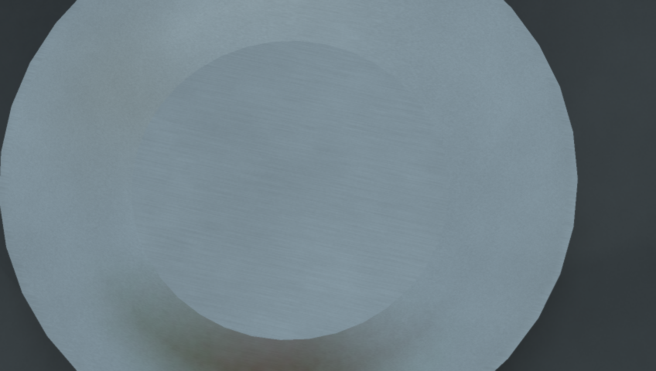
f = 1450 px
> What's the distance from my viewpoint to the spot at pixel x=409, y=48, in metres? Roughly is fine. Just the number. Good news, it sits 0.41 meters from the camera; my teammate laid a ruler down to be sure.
0.41
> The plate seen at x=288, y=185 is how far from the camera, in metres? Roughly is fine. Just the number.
0.4
